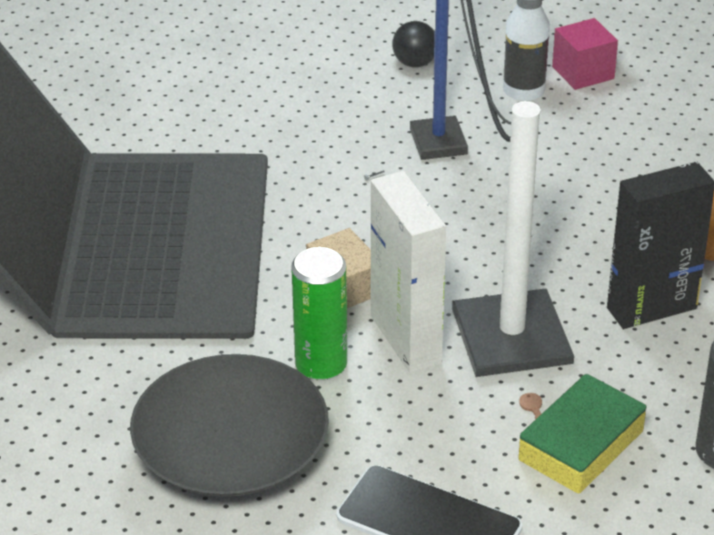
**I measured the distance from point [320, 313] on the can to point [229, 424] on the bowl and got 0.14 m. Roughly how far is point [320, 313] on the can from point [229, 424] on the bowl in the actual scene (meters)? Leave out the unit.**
0.14

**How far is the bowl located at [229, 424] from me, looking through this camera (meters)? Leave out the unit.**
1.83

